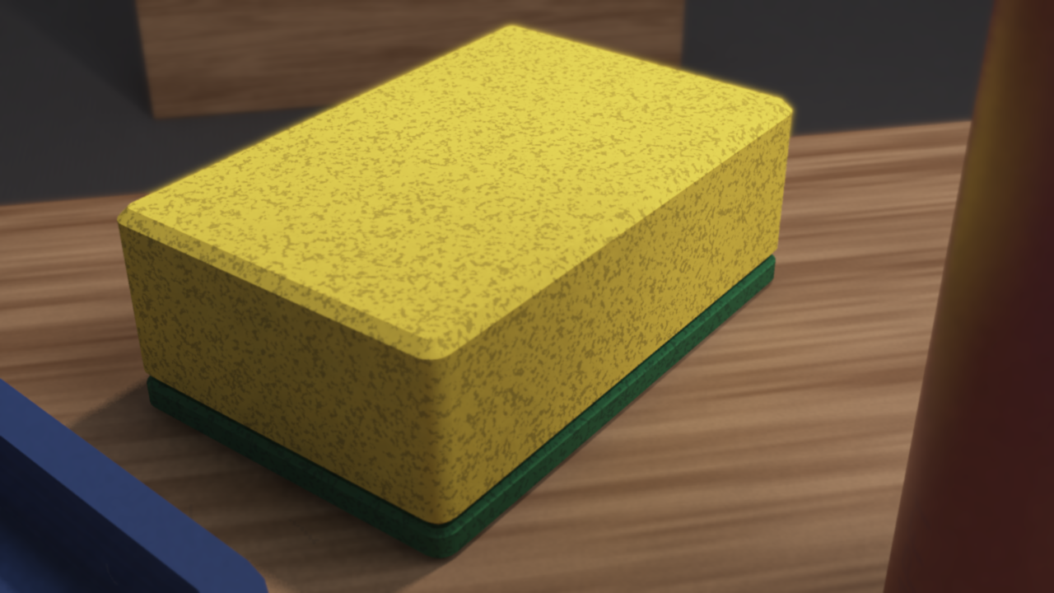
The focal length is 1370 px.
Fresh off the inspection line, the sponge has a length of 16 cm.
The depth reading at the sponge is 26.9 cm.
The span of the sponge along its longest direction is 16 cm.
